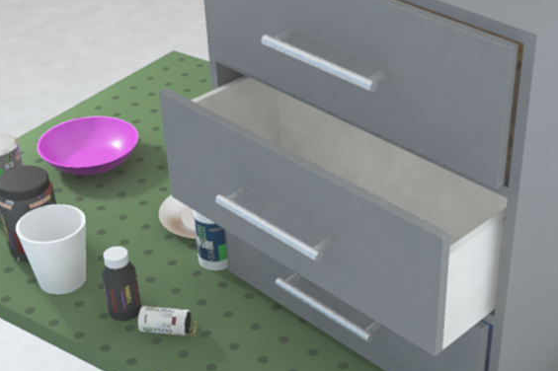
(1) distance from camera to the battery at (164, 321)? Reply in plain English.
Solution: Estimated at 51 inches.
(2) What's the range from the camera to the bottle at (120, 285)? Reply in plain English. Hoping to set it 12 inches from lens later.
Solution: Depth: 52 inches.
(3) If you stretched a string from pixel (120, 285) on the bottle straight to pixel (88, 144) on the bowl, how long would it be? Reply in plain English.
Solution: Looks like 18 inches.
